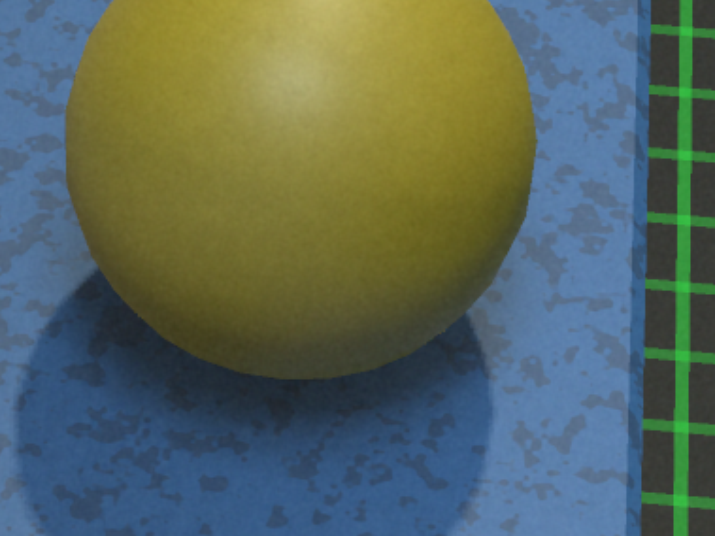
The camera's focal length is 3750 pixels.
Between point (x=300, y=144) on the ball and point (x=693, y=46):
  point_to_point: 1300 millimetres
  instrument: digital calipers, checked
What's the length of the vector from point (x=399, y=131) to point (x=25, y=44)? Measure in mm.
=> 93 millimetres
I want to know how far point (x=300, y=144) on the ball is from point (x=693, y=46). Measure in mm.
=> 1300 millimetres
